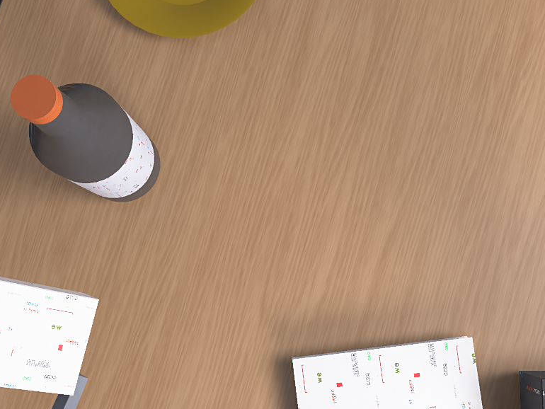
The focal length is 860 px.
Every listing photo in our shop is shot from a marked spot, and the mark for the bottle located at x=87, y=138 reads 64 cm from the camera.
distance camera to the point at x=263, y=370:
84 cm
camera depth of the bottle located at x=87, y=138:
64 cm
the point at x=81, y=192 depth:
86 cm
